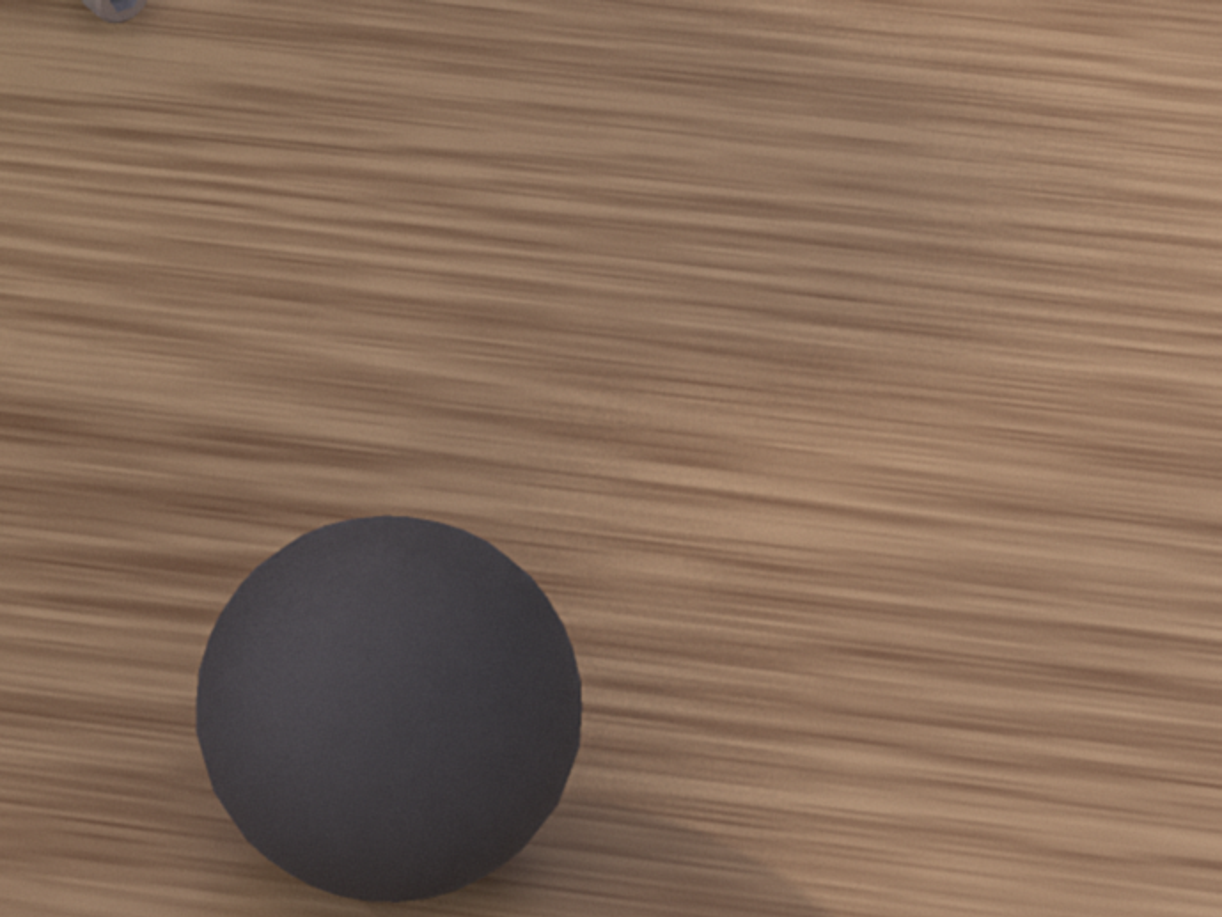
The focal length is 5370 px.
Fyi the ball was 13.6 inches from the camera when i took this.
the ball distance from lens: 13.6 inches
